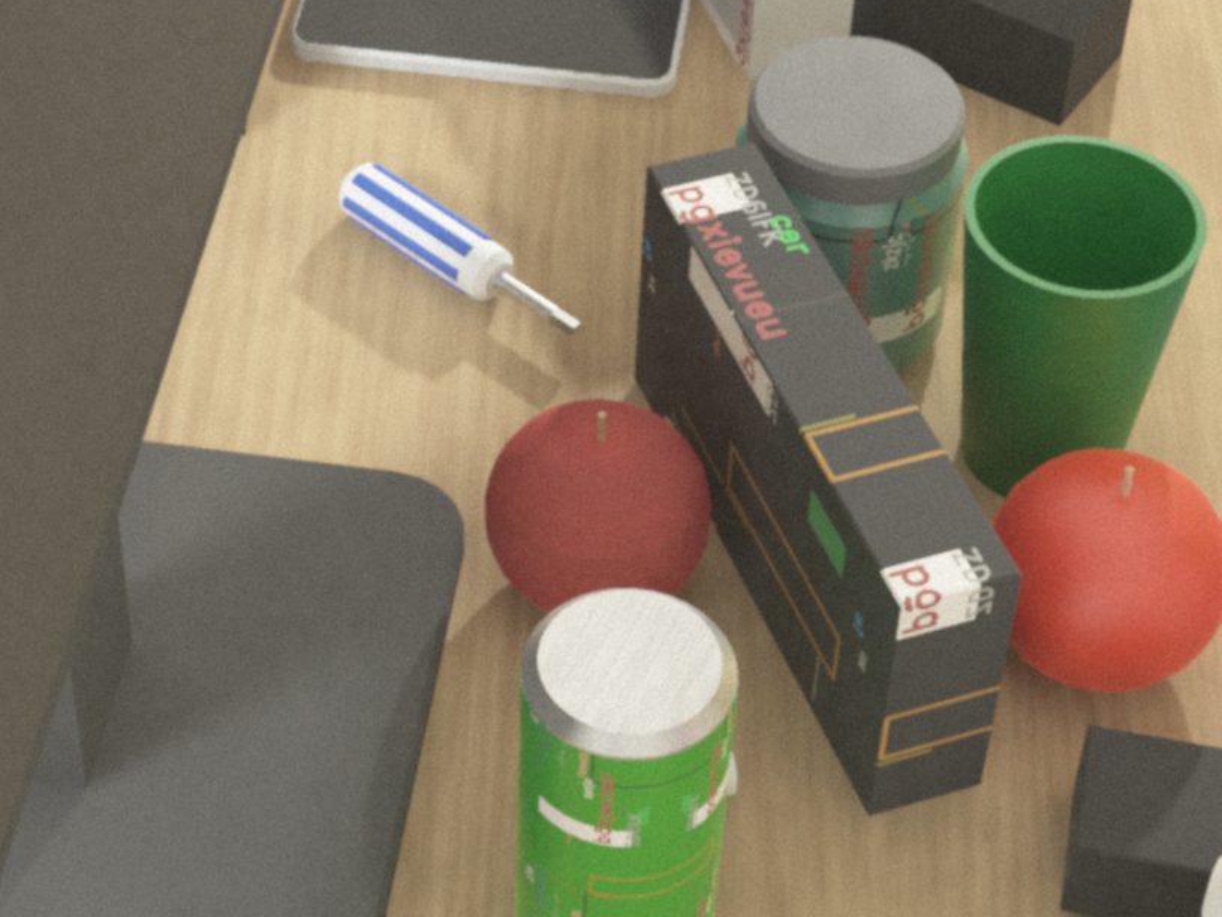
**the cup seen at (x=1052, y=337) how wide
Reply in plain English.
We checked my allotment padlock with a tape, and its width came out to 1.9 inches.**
The span of the cup seen at (x=1052, y=337) from edge to edge is 2.5 inches.

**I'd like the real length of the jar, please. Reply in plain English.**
The longest visible dimension of the jar is 3.4 inches.

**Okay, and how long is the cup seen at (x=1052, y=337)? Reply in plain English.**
The longest visible dimension of the cup seen at (x=1052, y=337) is 3.7 inches.

